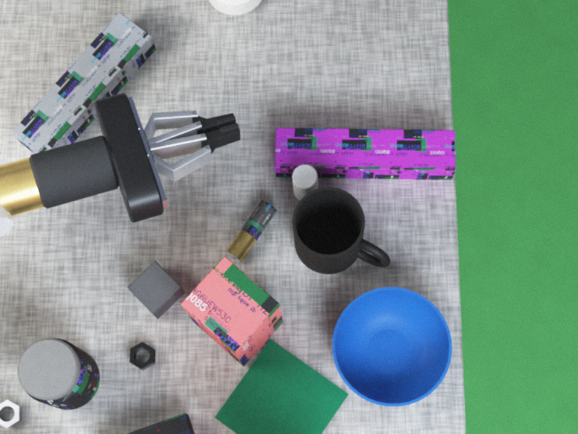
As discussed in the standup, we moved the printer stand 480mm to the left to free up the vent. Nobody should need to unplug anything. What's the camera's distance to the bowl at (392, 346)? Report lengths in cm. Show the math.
Actual span ≈ 12.4 cm
Opposite edges: (332, 347), (451, 347)
Span in the image = 451 - 332 = 119 px
Focal length ≈ 1100 px
Depth = focal length · actual span / span in the image = 1100 · 12.4 / 119 = 114.6 cm
